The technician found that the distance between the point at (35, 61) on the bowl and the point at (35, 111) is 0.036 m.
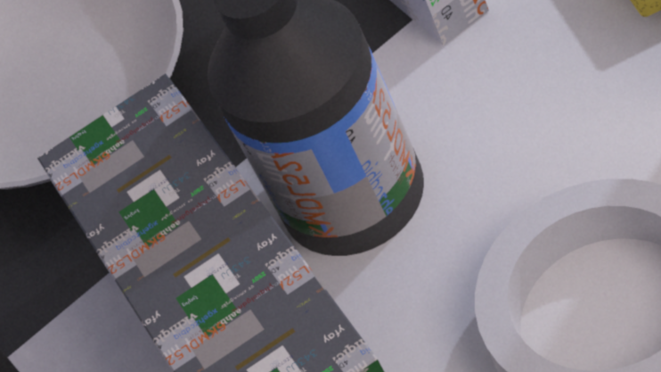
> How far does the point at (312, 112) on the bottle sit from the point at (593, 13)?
0.19 m
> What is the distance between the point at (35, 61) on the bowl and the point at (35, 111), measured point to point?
Straight line: 0.036 m.
